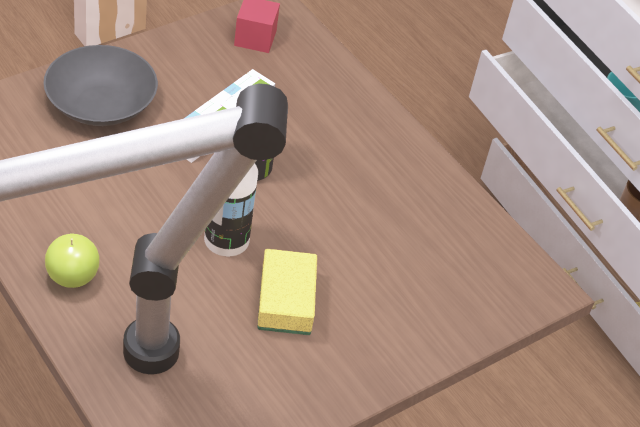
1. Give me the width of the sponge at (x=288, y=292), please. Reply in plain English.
Close to 0.2 feet.
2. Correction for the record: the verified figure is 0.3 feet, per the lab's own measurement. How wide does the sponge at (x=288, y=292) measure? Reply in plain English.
It's 0.3 feet, as stated.
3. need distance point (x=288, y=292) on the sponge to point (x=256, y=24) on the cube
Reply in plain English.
Straight line: 2.2 feet.
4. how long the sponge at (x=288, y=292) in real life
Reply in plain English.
0.5 feet end to end.
